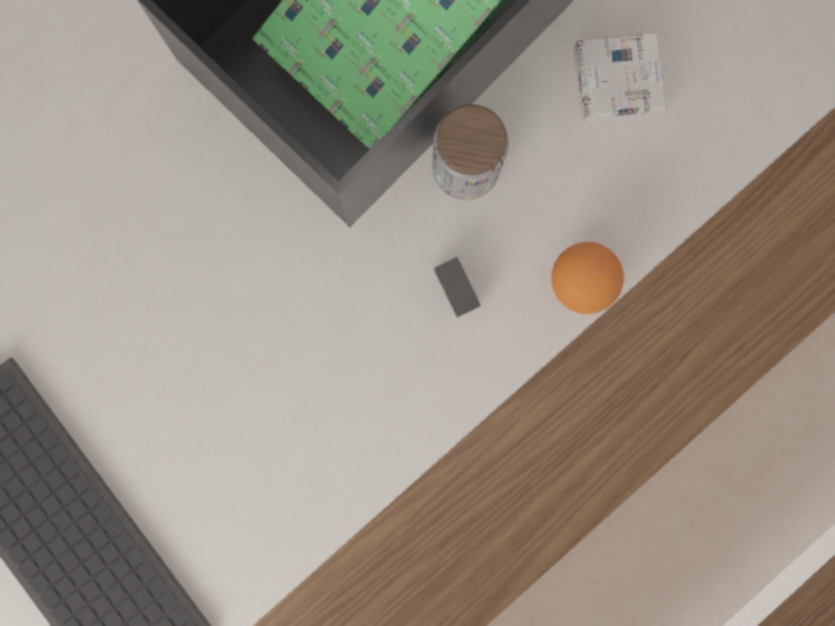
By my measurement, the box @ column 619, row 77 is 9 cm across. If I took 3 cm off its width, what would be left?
6 cm.
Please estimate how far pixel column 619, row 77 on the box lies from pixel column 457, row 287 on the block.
29 cm.
